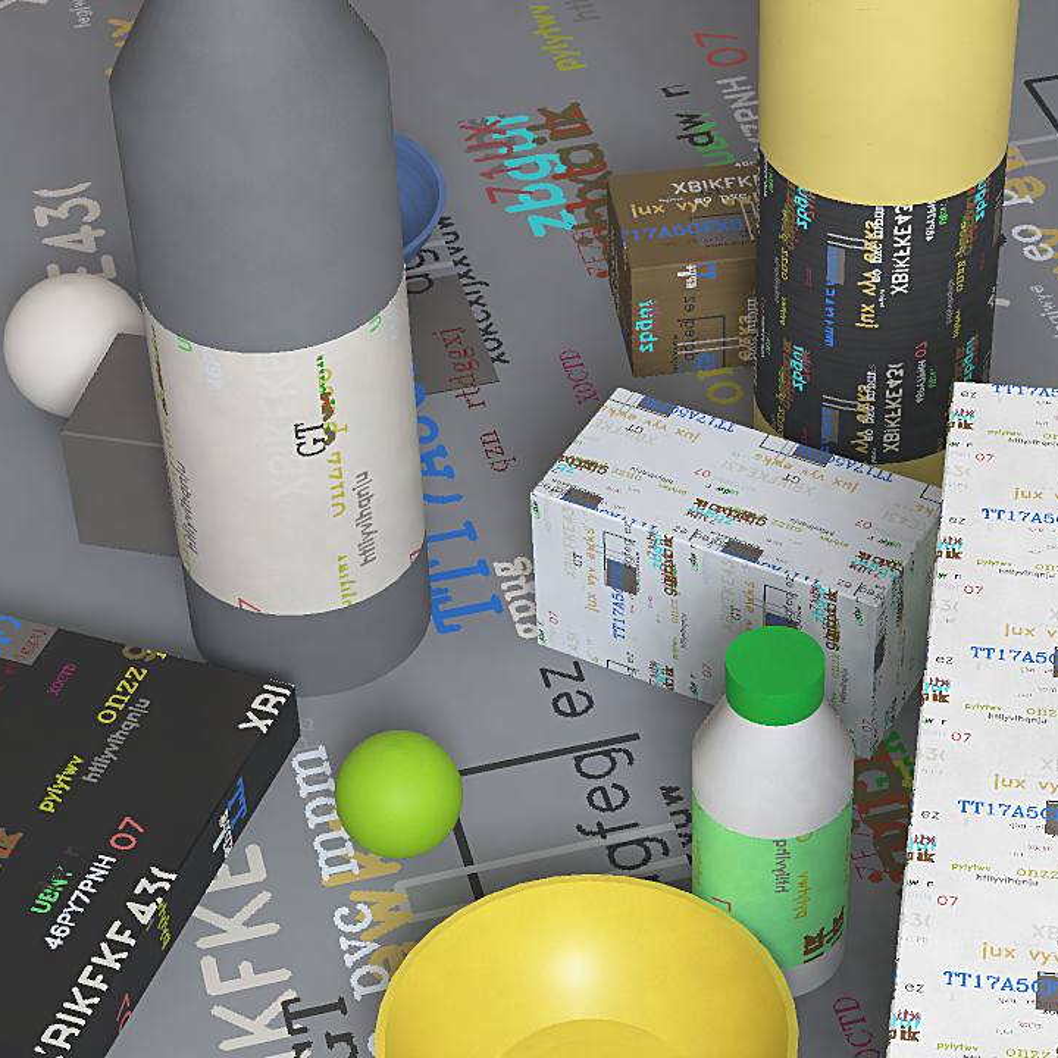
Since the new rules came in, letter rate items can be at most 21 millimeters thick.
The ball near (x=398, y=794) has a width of 42 millimeters.
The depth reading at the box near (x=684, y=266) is 1175 millimeters.
